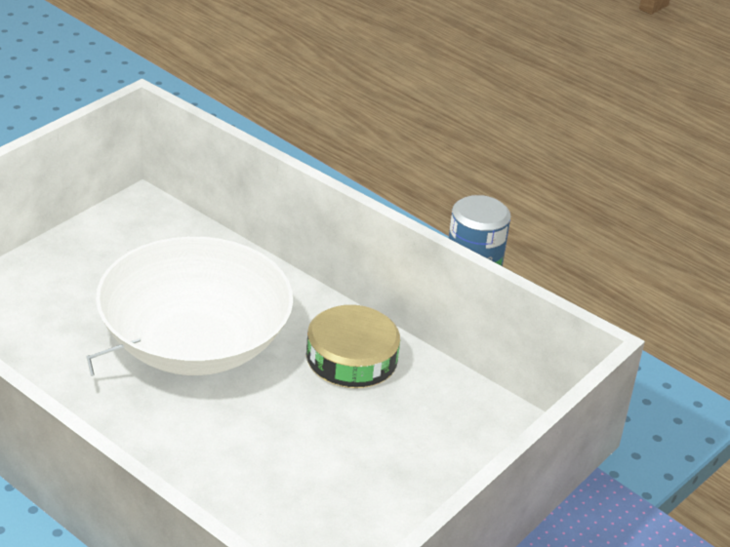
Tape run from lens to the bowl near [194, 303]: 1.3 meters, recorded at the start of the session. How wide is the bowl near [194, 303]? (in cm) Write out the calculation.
Distance: about 130.0 cm (as stated)
Edge pixels: (98, 306), (291, 306)
Span in the image = 291 - 98 = 193 px
Focal length: about 1430 px
Actual span = distance * span in the image / focal length = 130.0 * 193 / 1430 = 17.5 cm
